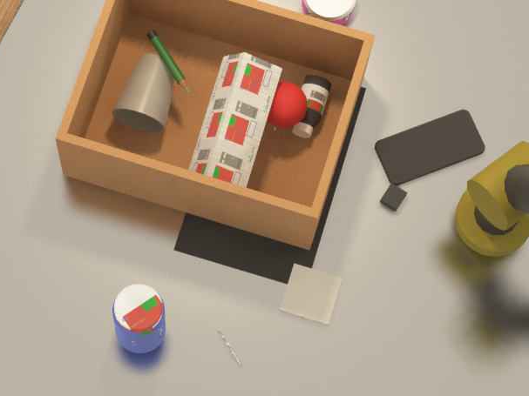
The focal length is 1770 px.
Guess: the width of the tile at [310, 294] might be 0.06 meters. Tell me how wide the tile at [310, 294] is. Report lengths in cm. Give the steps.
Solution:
Depth ≈ 268.4 cm
Endpoints: (286, 286), (335, 301)
Size in pixels = √((335 − 286)² + (301 − 286)²) = 51 px
Actual size = depth × size in pixels / focal length = 268.4 × 51 / 1770 = 7.7 cm
